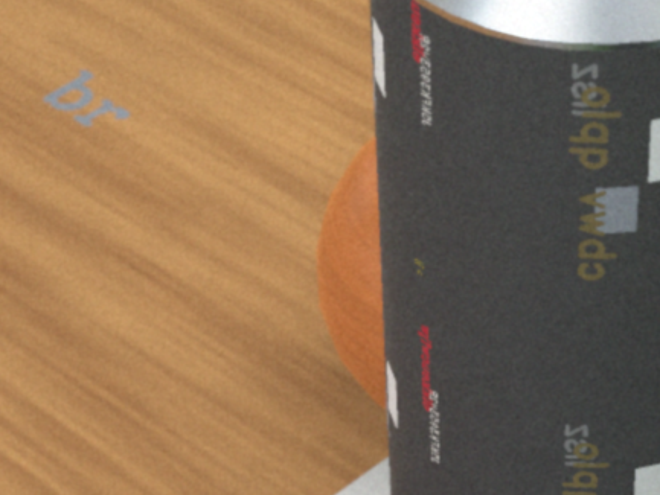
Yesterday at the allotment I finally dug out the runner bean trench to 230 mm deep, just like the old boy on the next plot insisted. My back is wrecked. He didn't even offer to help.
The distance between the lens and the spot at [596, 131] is 280 mm.
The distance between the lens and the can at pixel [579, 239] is 290 mm.
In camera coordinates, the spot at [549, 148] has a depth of 283 mm.
